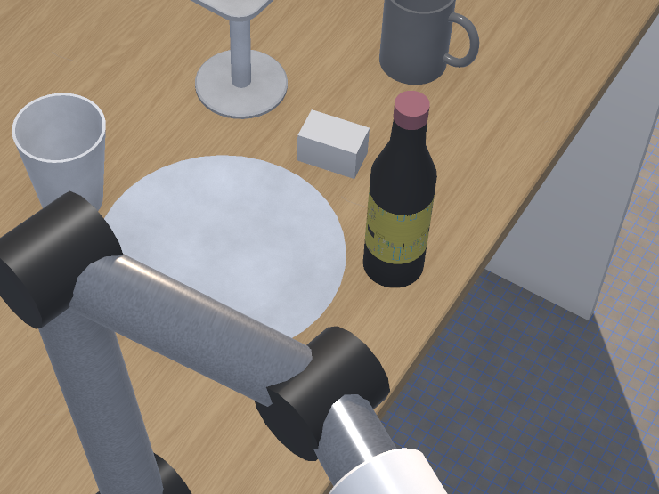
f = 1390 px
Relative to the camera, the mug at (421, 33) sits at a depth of 1450 mm.
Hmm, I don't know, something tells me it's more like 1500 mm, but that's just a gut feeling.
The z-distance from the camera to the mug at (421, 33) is 1450 mm.
